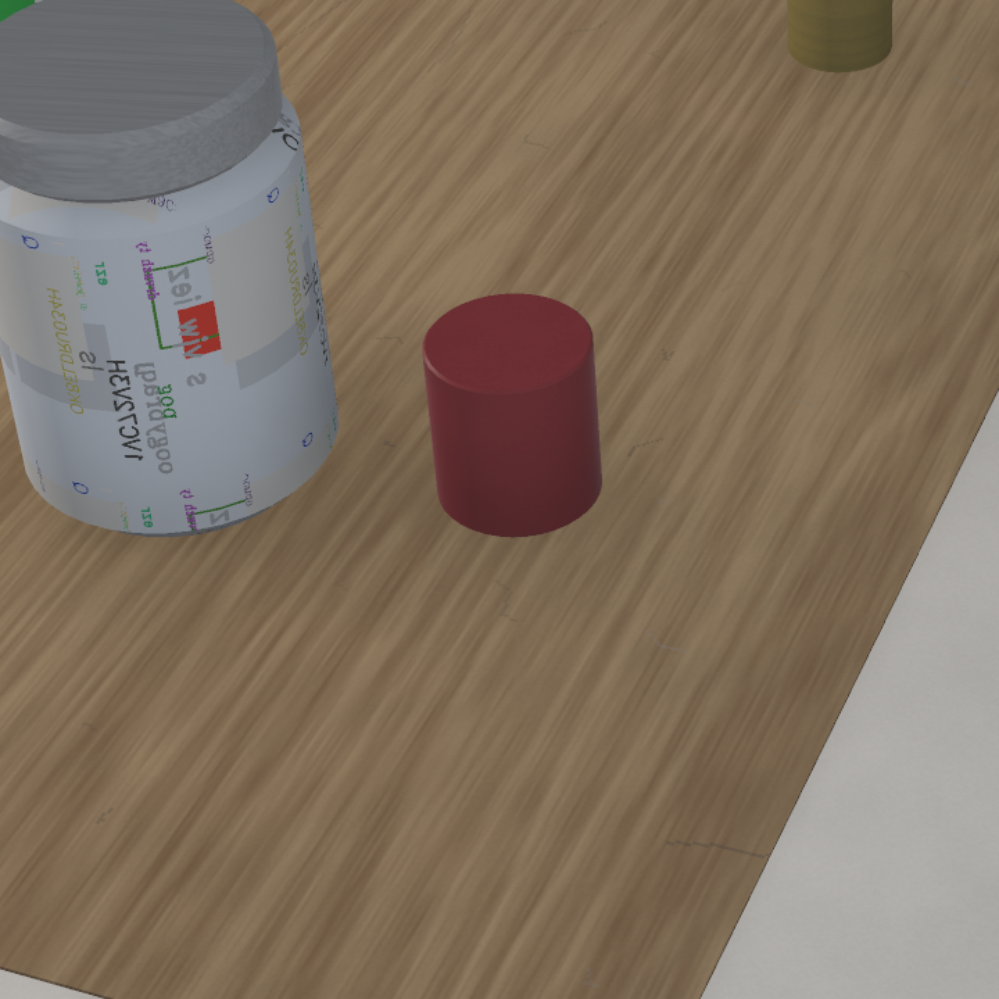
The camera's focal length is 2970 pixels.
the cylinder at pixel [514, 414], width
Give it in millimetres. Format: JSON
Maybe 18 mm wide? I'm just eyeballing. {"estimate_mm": 33}
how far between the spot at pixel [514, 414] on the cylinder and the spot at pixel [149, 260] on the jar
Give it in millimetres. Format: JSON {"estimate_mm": 77}
